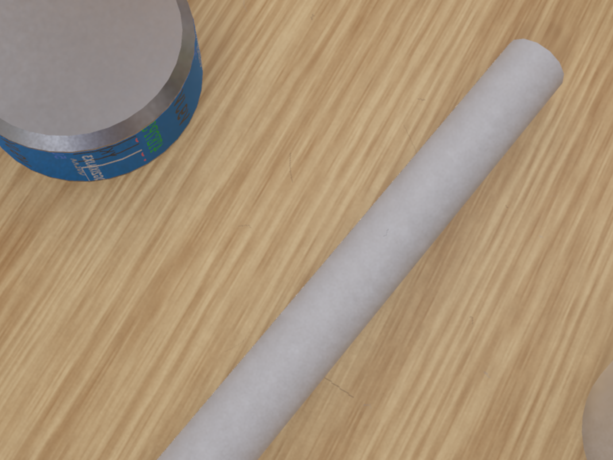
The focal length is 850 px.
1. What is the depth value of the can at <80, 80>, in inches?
~11.4 inches.
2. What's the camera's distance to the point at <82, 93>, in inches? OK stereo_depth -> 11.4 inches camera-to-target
11.4 inches.
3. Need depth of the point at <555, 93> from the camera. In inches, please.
~13 inches.
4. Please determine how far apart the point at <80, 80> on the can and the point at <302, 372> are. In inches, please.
~4.9 inches.
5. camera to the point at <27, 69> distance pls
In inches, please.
~11.5 inches.
